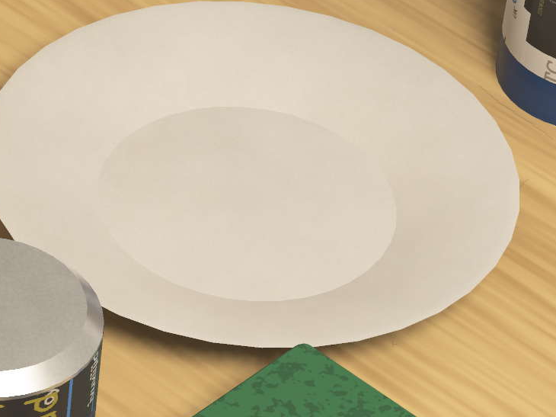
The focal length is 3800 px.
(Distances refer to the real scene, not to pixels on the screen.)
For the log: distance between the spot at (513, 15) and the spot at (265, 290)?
approximately 12.9 cm
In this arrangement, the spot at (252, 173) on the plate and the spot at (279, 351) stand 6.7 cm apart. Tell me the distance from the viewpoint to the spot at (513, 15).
approximately 105.4 cm
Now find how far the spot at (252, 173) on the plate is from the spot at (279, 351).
6.7 cm
